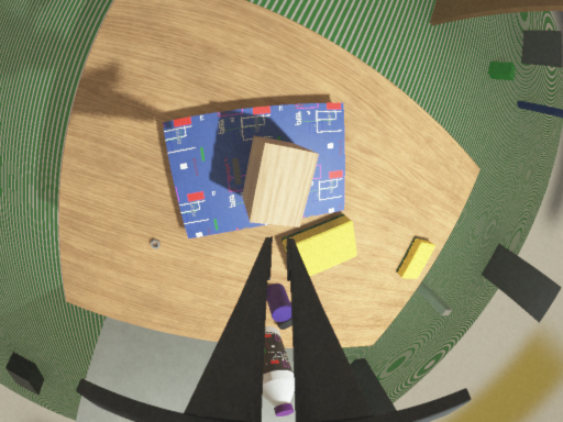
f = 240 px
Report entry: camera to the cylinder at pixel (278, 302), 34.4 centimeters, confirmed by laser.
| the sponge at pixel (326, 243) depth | 34.3 centimeters |
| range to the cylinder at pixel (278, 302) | 34.4 centimeters |
